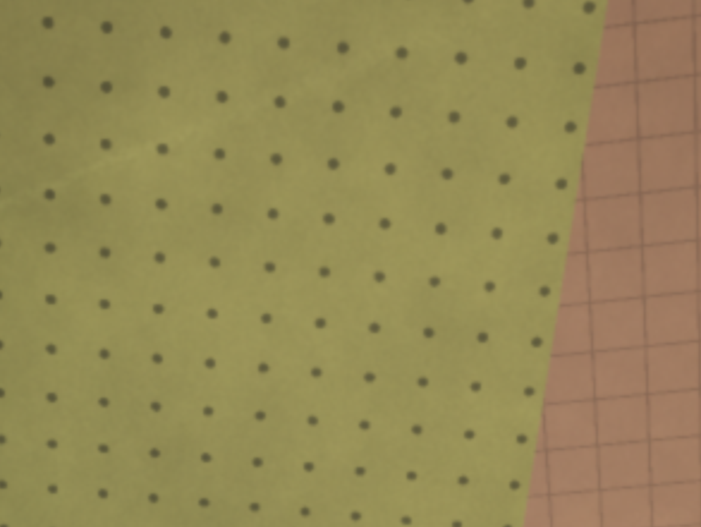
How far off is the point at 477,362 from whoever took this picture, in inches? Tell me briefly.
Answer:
Along the camera's viewing axis, the point at 477,362 is 6 inches out.
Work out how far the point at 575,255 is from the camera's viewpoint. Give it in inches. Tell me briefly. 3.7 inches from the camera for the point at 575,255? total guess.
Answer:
The distance between the lens and the point at 575,255 is 5.8 inches.
